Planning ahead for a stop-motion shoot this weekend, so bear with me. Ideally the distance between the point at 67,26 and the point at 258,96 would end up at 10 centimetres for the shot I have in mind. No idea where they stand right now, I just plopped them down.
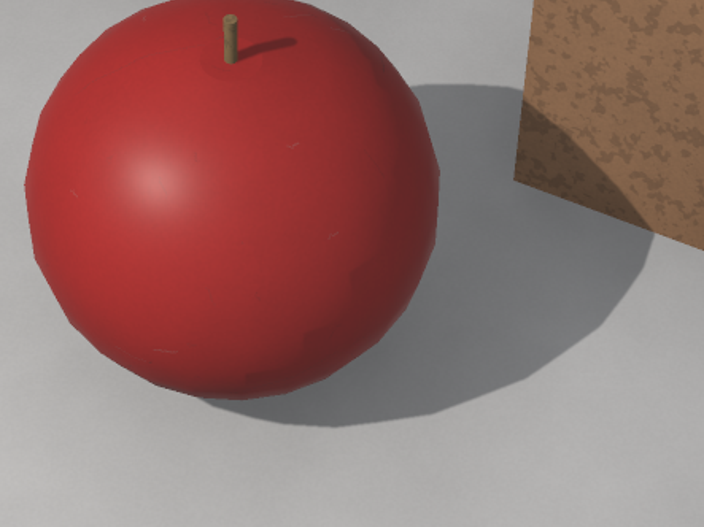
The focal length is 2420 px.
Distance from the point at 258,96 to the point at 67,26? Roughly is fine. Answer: Somewhere around 13 centimetres.
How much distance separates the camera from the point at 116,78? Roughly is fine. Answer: The point at 116,78 sits about 45 centimetres away.
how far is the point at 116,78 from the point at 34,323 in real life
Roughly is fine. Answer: Roughly 7 centimetres in a straight line.
